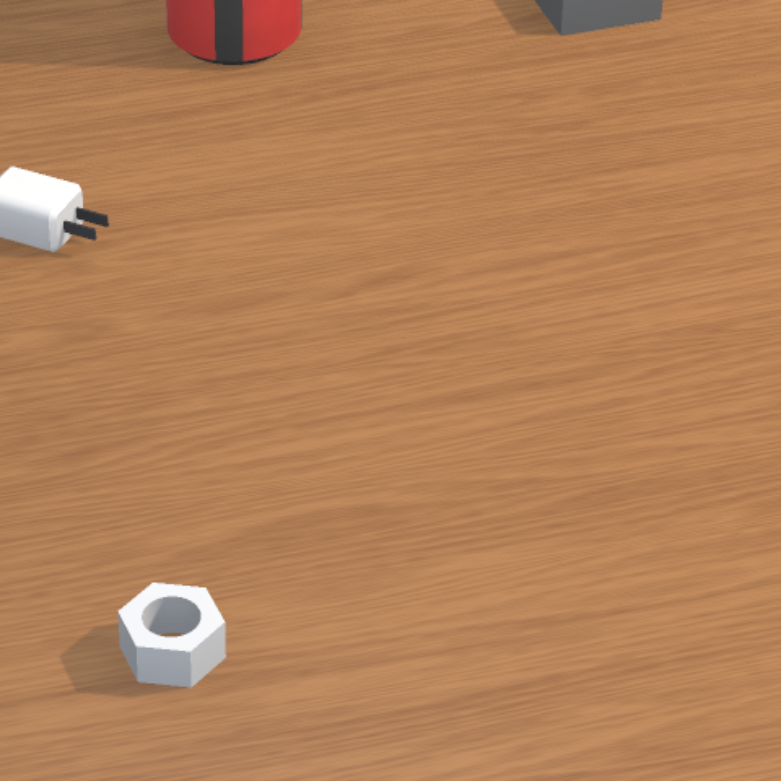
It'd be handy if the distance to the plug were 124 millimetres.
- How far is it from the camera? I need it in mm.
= 1336
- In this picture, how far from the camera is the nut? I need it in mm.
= 1096
